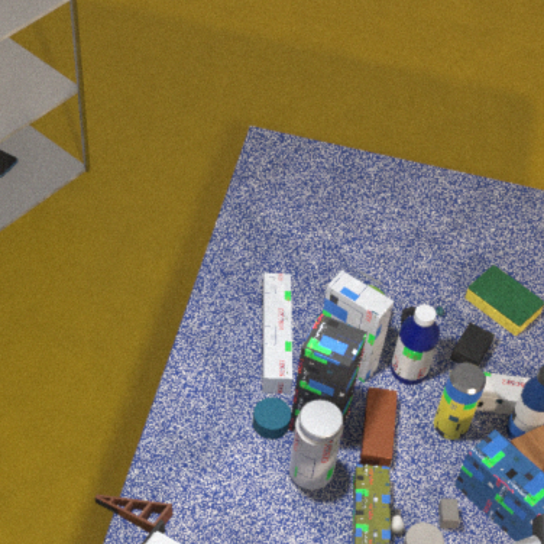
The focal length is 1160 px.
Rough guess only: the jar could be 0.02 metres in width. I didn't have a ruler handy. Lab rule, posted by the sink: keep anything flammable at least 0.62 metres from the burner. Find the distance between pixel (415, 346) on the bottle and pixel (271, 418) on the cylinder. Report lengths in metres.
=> 0.24
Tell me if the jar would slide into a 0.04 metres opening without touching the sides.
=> Nope.
